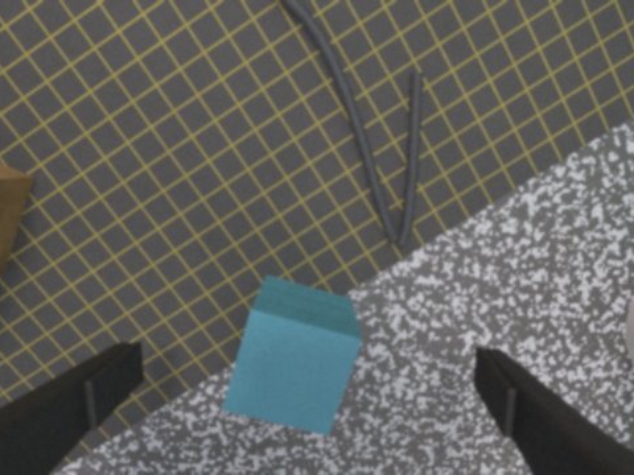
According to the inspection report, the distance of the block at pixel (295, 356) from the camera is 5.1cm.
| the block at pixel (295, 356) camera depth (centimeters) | 5.1 |
